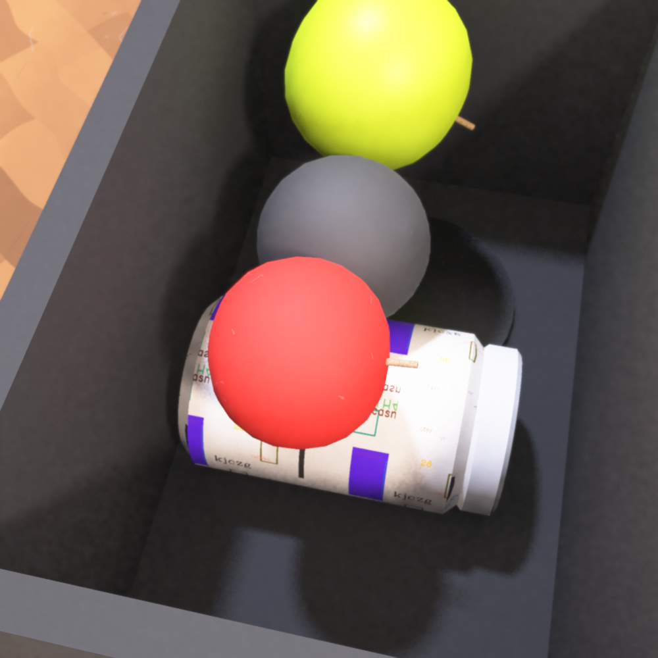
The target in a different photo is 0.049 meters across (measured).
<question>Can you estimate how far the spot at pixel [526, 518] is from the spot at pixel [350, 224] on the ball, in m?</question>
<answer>0.161 meters</answer>
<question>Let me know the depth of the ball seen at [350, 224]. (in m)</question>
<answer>0.31 meters</answer>
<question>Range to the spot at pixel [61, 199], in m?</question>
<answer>0.268 meters</answer>
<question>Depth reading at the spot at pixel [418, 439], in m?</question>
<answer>0.334 meters</answer>
